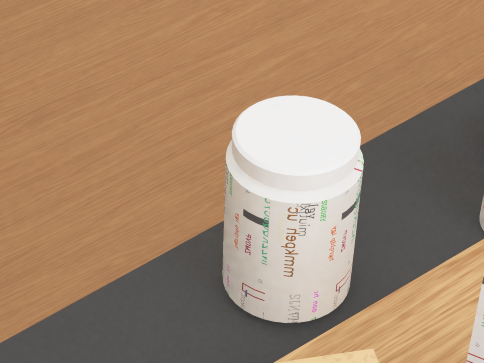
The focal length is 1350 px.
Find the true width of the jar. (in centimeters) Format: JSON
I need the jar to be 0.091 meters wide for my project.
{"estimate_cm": 8.1}

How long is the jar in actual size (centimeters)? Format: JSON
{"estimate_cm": 14.1}

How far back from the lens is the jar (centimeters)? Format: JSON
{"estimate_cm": 78.2}

